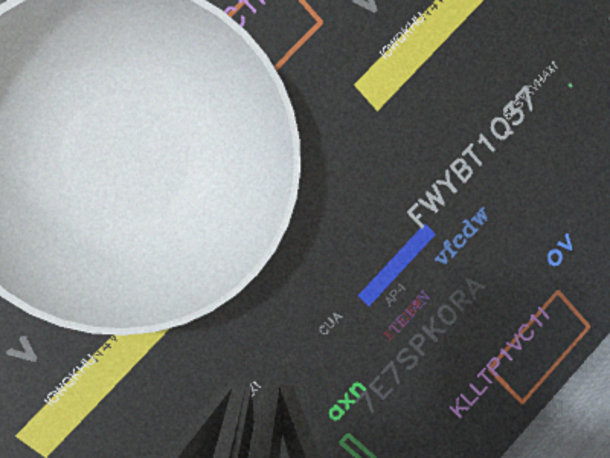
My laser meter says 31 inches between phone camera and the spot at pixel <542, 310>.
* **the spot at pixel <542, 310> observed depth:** 31 inches.
